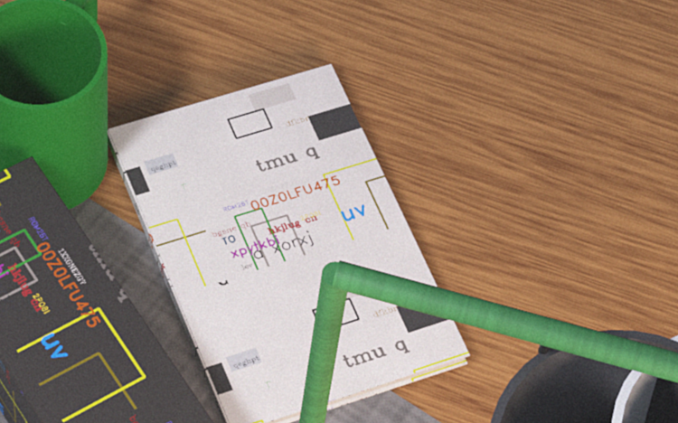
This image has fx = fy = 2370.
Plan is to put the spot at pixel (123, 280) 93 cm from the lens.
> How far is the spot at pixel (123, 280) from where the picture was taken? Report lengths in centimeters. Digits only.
126.6
